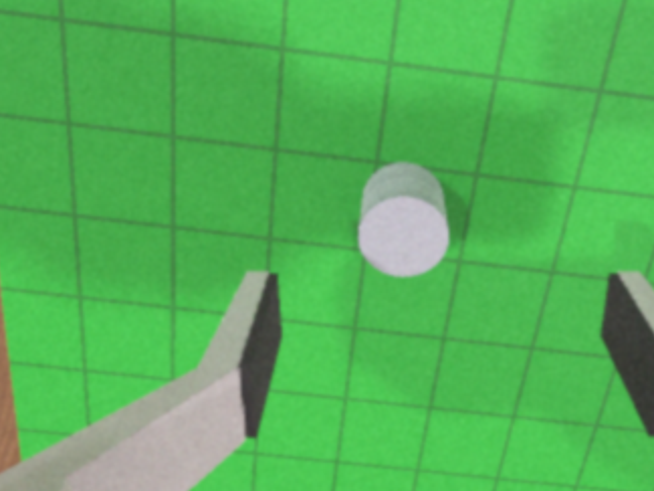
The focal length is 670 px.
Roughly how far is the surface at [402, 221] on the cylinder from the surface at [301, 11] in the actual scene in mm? about 55 millimetres
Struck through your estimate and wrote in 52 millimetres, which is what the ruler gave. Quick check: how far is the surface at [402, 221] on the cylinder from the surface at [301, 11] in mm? 52 millimetres
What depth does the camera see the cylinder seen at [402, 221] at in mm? about 147 millimetres
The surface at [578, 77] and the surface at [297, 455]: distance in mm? about 137 millimetres
